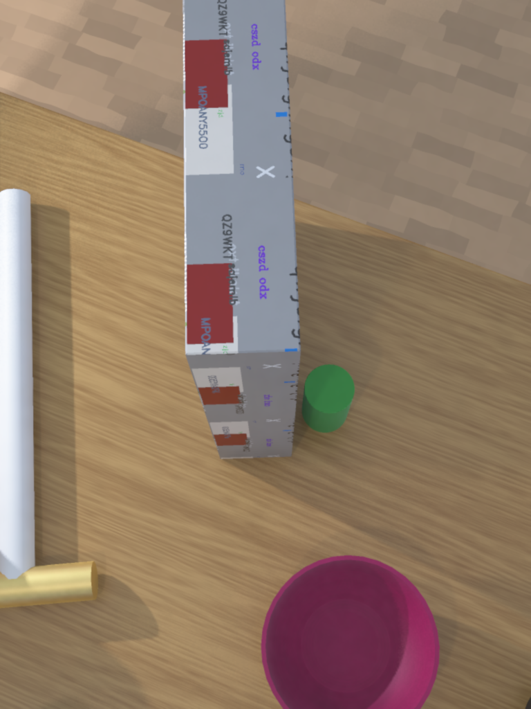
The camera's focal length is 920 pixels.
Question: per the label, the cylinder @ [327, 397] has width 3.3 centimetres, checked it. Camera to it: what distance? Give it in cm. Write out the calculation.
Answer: Physical size = 3.3 cm (your figure)
Endpoints: (303, 392), (350, 404)
Apparent size = sqrt((350 - 303)^2 + (404 - 392)^2) = 49 px
Depth = focal length * physical size / apparent size = 920 * 3.3 / 49 = 62.0 cm
